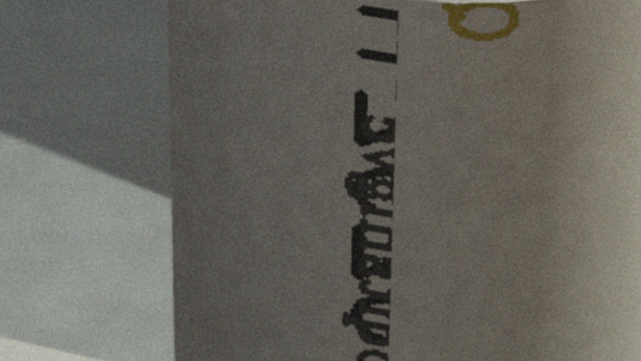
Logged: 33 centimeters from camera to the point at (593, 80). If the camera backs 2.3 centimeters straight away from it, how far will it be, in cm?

35.3 centimeters

